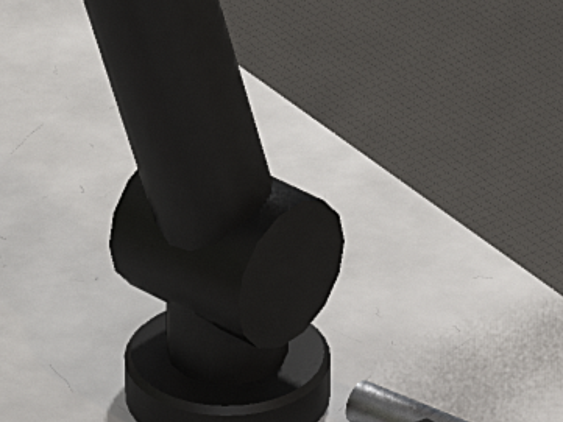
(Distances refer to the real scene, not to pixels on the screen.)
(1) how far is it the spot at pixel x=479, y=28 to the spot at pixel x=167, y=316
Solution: 2.32 metres
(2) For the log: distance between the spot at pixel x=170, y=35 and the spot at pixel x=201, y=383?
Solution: 0.27 metres
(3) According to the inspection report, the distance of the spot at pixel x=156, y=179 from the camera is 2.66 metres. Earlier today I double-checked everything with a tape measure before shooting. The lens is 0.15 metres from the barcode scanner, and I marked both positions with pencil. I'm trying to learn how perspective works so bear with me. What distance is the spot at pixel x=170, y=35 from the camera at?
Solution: 2.57 metres
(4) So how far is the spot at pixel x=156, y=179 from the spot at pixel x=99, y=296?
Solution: 0.25 metres
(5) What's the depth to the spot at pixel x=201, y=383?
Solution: 2.75 metres
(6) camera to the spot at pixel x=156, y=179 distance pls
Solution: 2.66 metres
